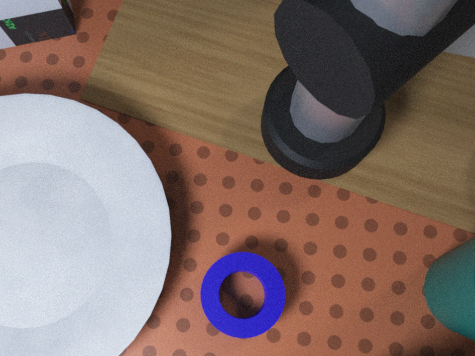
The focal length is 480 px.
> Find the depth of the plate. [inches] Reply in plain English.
Estimated at 13.5in.
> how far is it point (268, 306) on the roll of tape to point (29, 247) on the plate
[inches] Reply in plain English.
Around 6.8in.
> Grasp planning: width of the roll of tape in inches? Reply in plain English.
I'd estimate 2.2in.
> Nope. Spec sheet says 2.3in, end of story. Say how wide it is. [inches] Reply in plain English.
I'll go with the given 2.3in.
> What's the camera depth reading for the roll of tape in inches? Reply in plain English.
The depth is 13.1in.
